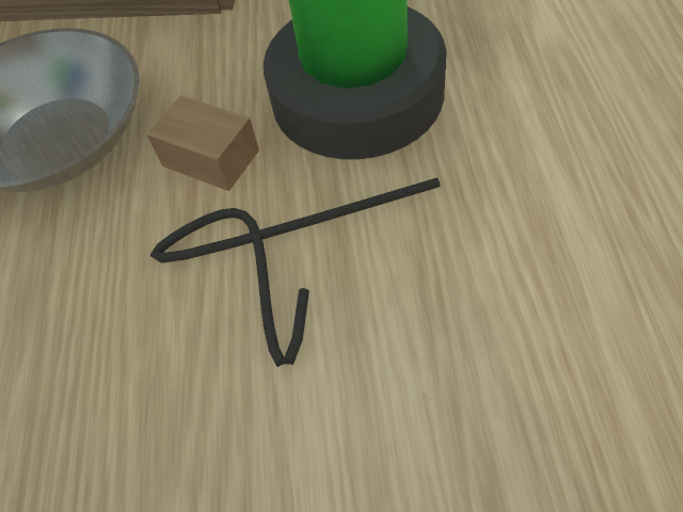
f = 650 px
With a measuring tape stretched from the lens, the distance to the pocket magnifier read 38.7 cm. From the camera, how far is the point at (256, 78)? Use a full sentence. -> The point at (256, 78) is at a depth of 39.1 cm.
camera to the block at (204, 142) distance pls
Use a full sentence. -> Along the camera's viewing axis, the block at (204, 142) is 33.2 cm out.
